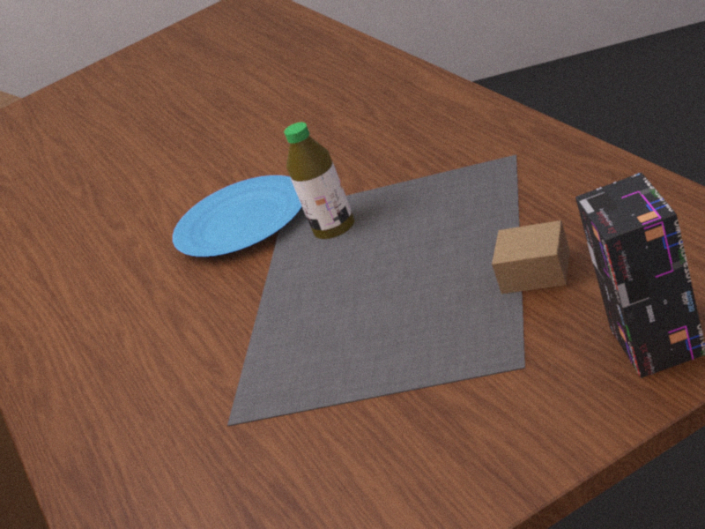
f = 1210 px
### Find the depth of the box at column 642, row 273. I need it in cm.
Looks like 110.9 cm.

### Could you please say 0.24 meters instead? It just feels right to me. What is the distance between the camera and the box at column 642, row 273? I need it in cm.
The box at column 642, row 273 sits about 110.9 cm away.

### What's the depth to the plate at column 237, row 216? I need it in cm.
It's 171.7 cm away.

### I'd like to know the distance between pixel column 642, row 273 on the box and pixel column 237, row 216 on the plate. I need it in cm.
Just about 74.9 cm.

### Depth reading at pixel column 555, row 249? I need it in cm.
Maybe 131.9 cm.

